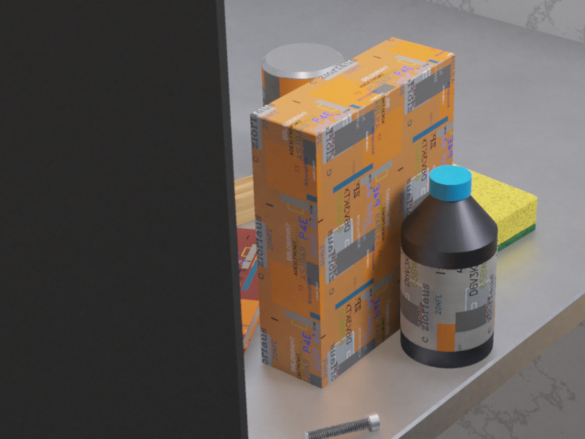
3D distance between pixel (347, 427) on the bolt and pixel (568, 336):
827 mm
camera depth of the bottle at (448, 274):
1062 mm
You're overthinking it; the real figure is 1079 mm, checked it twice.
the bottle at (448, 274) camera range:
1079 mm
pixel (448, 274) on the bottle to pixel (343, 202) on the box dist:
96 mm
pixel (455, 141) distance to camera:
1449 mm
